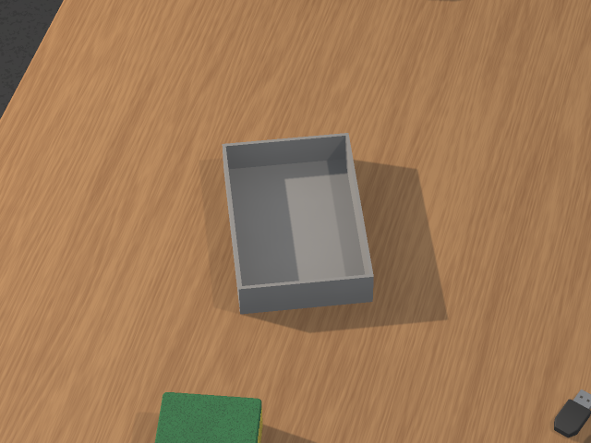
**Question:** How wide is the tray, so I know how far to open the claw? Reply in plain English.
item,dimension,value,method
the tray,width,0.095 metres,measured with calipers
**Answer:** 0.095 metres wide.

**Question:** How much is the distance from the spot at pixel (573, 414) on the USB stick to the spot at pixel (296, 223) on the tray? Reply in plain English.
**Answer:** Straight line: 0.251 metres.

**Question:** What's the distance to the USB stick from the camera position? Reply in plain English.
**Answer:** The camera is 1.197 metres from the USB stick.

